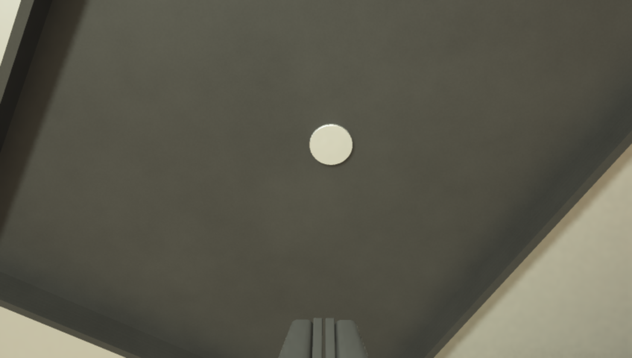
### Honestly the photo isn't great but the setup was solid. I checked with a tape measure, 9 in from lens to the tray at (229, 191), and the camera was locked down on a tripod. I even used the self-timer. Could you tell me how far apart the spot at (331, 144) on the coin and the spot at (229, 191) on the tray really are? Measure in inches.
2 in.

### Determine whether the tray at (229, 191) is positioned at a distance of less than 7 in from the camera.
No.

